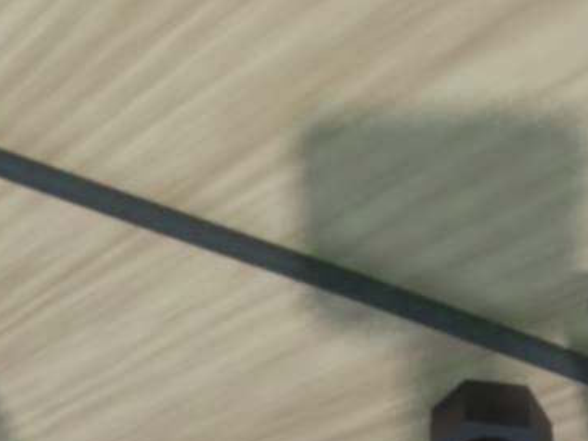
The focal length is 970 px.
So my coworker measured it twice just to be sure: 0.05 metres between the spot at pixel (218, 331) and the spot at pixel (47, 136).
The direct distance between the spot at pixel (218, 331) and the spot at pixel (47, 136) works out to 0.05 metres.
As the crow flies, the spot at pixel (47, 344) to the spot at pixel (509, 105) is 0.1 metres.
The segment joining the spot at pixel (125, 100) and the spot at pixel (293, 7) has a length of 0.03 metres.
